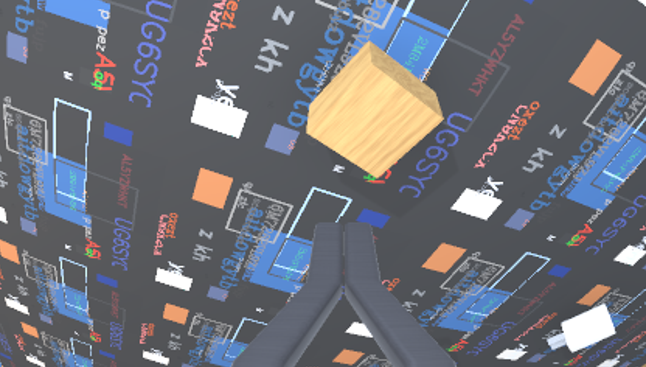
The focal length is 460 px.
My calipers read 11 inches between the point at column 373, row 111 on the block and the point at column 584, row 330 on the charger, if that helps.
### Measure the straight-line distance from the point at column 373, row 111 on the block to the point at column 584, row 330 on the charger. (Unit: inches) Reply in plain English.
In the real scene, the point at column 373, row 111 on the block and the point at column 584, row 330 on the charger are separated by 11 inches, point to point.

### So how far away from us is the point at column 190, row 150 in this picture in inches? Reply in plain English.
The distance between the lens and the point at column 190, row 150 is 9.2 inches.

